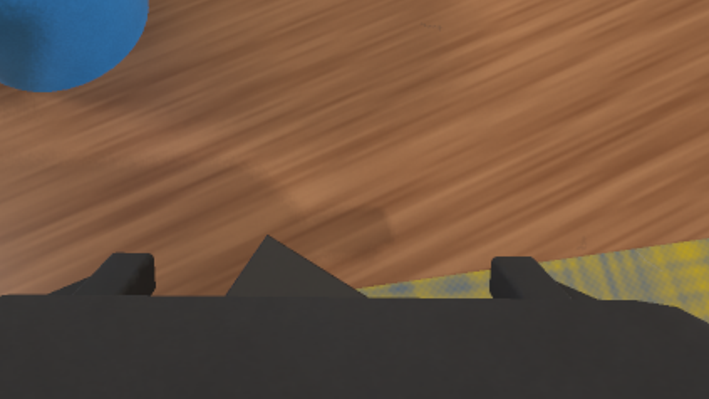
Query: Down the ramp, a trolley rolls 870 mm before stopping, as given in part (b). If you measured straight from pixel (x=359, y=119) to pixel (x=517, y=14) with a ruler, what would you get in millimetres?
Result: 66 mm.
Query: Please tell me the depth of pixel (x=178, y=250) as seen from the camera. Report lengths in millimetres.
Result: 160 mm.
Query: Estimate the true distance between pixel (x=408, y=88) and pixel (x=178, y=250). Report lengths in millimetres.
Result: 85 mm.
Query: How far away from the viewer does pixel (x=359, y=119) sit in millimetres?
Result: 176 mm.
